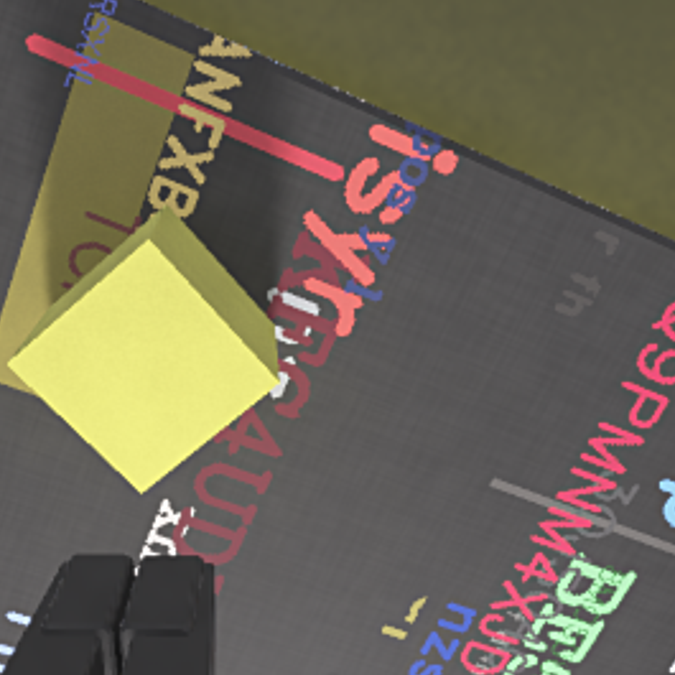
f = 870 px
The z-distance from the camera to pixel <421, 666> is 248mm.
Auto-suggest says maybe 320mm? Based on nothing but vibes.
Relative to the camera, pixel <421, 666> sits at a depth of 248mm.
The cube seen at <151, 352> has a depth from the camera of 171mm.
